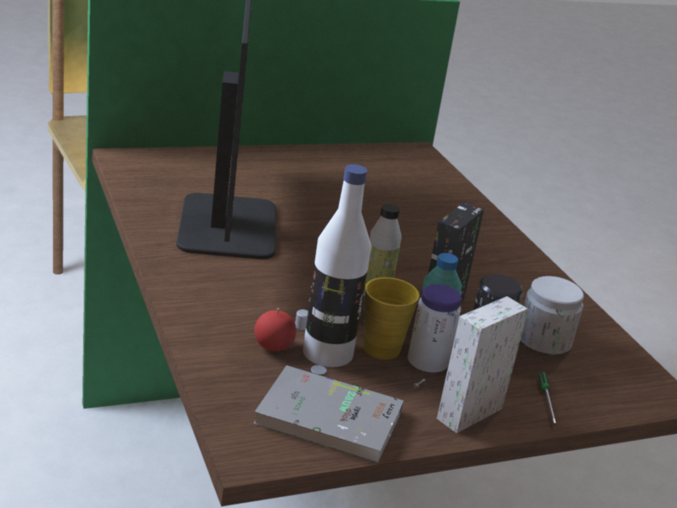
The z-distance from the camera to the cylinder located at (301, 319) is 1.55 m.
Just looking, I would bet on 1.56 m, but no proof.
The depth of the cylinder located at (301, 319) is 1.55 m.
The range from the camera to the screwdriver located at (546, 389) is 1.49 m.
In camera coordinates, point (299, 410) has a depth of 1.35 m.
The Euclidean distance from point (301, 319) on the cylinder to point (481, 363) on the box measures 0.32 m.
